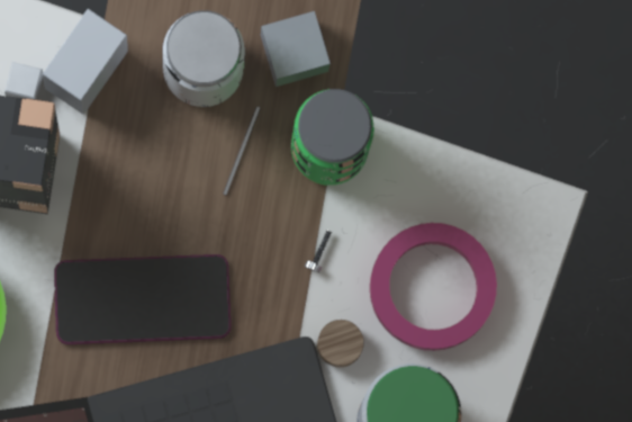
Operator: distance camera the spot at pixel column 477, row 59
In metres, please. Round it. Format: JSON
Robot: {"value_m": 4.8}
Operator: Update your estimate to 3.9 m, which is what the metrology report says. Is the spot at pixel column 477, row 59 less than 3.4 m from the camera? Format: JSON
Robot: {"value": false}
